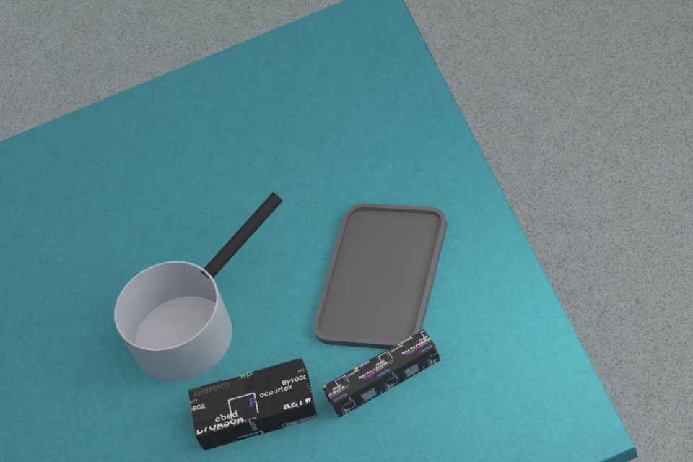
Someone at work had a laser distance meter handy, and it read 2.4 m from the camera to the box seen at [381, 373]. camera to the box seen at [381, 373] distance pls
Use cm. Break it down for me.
Depth = 240.0 cm, as given
No estimate is needed, so the answer is 240.0 cm.
